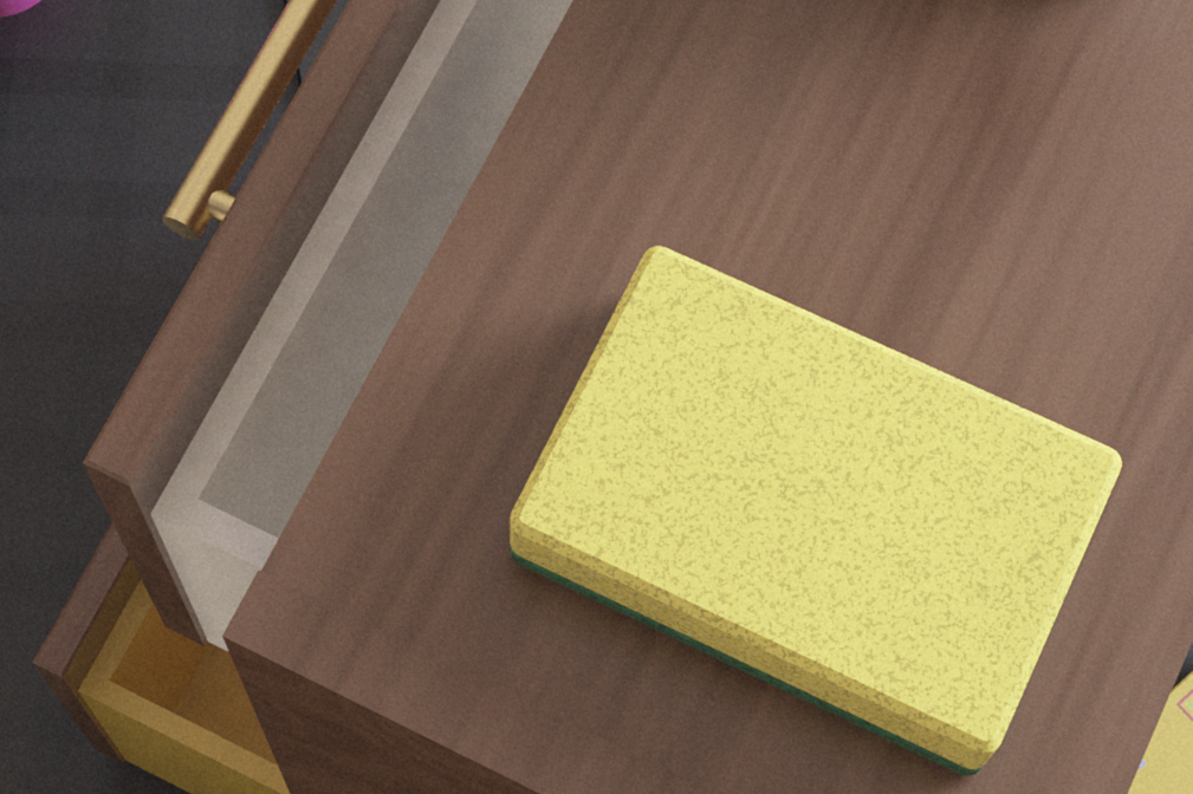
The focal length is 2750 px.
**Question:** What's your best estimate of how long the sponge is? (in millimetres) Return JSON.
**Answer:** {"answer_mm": 106}

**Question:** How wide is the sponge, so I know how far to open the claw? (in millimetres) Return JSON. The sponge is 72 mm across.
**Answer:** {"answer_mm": 72}

